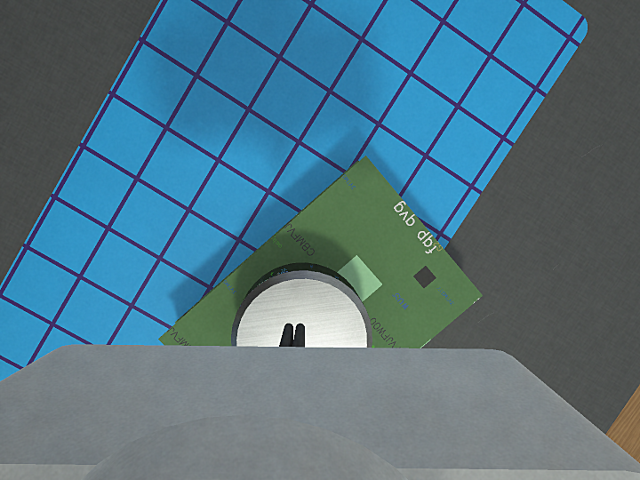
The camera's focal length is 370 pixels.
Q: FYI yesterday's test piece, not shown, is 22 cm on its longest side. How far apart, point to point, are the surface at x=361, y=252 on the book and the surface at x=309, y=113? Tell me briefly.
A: Around 10.9 cm, point to point.
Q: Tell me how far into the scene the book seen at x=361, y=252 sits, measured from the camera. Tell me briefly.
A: Around 25 cm.
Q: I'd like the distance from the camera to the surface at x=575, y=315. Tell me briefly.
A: The surface at x=575, y=315 sits about 30 cm away.
